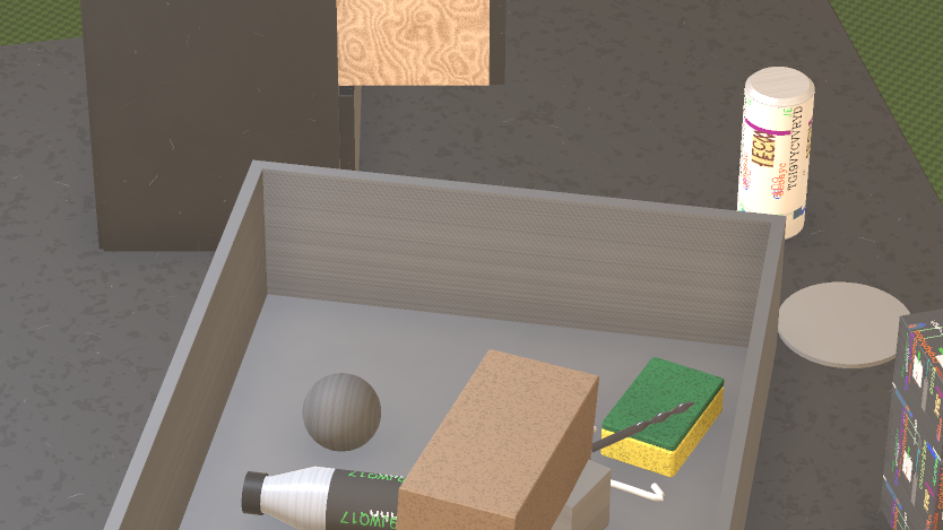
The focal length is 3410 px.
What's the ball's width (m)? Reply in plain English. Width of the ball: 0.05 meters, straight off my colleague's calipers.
The span of the ball from edge to edge is 0.05 meters.
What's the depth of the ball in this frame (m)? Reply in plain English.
Relative to the camera, the ball sits at a depth of 2.21 meters.
